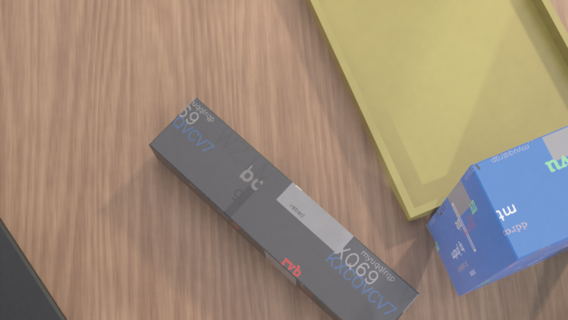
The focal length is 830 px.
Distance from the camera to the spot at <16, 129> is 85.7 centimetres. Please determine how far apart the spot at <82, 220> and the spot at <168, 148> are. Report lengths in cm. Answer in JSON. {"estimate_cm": 12}
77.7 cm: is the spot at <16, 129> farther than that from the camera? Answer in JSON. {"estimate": true}
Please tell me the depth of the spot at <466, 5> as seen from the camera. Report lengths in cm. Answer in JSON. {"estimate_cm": 88.1}
